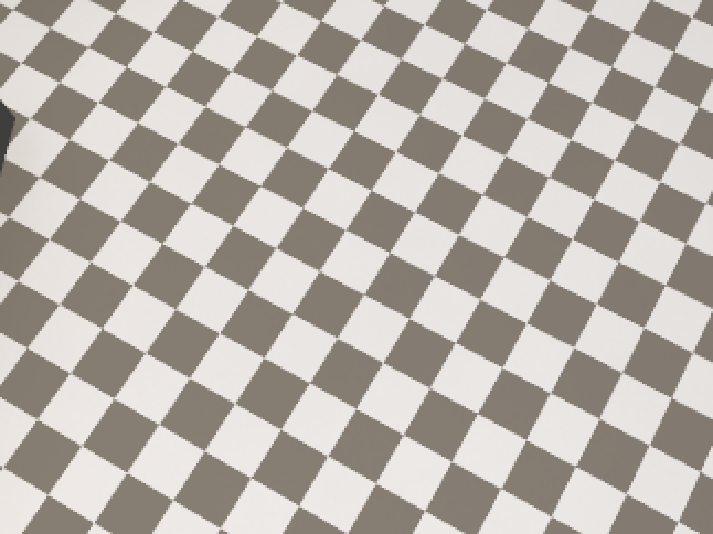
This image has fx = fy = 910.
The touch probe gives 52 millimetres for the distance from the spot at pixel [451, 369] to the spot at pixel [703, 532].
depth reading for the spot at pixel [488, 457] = 160 millimetres
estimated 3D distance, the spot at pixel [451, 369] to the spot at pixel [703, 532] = 52 millimetres
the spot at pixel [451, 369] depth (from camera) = 166 millimetres
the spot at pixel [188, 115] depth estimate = 190 millimetres
